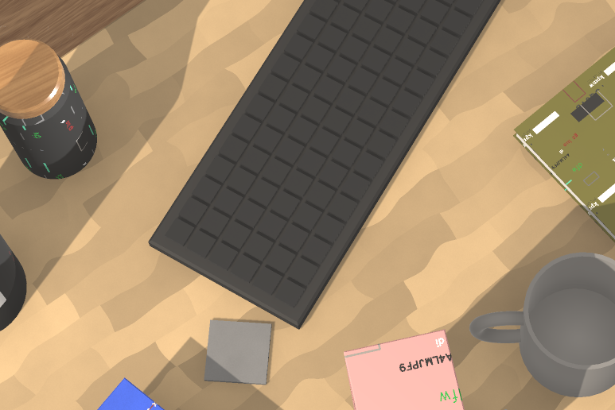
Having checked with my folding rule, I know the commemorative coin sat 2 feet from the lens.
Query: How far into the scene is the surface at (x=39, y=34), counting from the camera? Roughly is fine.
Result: 7 feet
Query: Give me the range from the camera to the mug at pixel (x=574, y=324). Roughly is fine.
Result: 4 feet
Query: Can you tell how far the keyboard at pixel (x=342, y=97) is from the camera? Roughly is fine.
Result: 5 feet
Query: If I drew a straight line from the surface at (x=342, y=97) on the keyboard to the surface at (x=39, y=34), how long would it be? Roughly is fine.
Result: 3 feet
